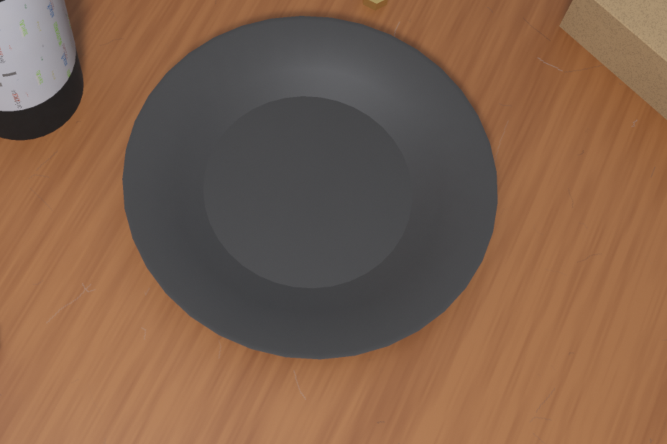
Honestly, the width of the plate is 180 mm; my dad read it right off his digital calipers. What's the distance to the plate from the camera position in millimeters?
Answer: 535 mm
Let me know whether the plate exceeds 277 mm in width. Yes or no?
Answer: no
